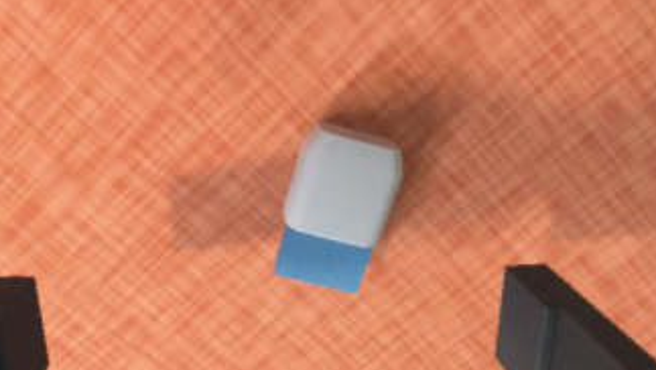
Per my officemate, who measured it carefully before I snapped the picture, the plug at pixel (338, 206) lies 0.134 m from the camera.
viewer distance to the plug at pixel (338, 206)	0.134 m.
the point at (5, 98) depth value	0.131 m.
